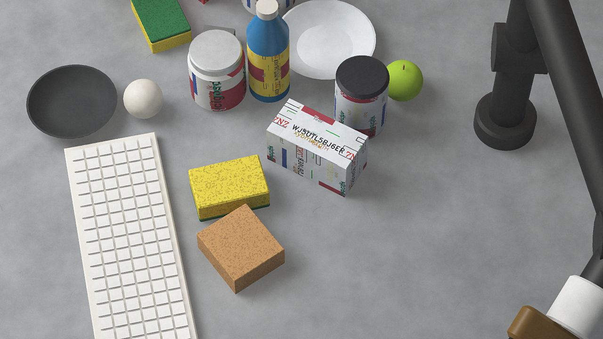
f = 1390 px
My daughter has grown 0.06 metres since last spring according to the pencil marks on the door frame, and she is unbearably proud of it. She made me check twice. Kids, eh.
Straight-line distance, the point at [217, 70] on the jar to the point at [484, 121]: 0.38 metres.
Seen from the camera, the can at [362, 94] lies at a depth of 1.88 metres.
